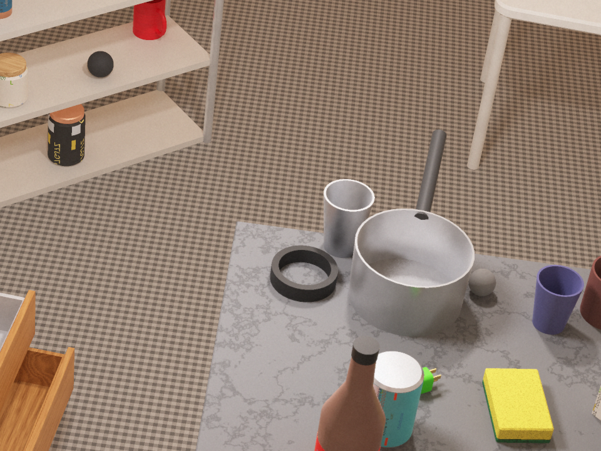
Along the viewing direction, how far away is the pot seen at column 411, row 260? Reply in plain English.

The pot seen at column 411, row 260 has a depth from the camera of 7.8 ft.

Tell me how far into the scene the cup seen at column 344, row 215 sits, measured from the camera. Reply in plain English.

The scene depth at the cup seen at column 344, row 215 is 7.6 ft.

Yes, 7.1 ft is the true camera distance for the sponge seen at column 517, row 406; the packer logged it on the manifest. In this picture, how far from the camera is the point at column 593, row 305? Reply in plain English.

The point at column 593, row 305 sits 7.6 ft from the camera.

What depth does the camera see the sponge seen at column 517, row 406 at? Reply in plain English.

Along the camera's viewing axis, the sponge seen at column 517, row 406 is 7.1 ft out.

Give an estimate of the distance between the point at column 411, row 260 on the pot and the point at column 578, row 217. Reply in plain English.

The segment joining the point at column 411, row 260 on the pot and the point at column 578, row 217 has a length of 4.9 ft.

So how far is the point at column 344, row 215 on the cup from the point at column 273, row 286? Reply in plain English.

As the crow flies, the point at column 344, row 215 on the cup to the point at column 273, row 286 is 0.5 ft.

